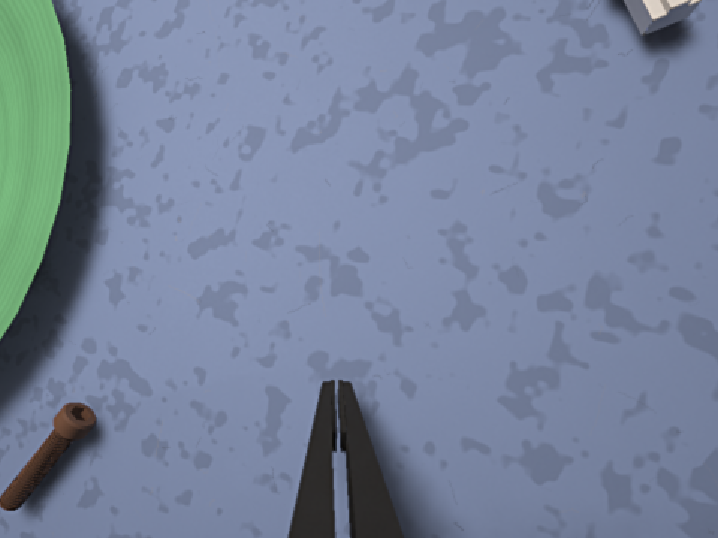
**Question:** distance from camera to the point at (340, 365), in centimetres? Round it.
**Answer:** 13

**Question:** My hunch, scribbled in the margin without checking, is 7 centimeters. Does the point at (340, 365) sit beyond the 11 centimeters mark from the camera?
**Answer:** Yes

